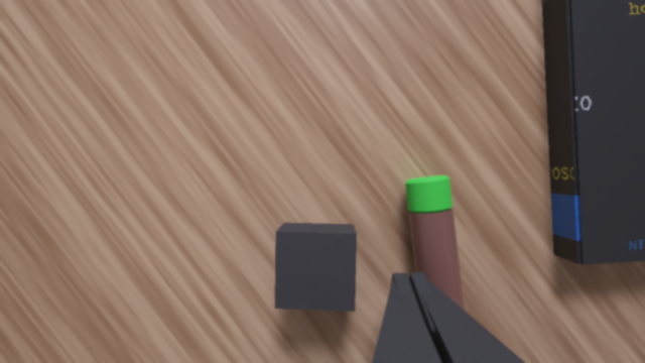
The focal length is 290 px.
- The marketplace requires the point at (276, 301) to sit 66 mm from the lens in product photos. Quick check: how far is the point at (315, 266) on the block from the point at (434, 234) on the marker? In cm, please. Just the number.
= 4.4
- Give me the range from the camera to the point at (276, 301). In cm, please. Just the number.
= 10.4
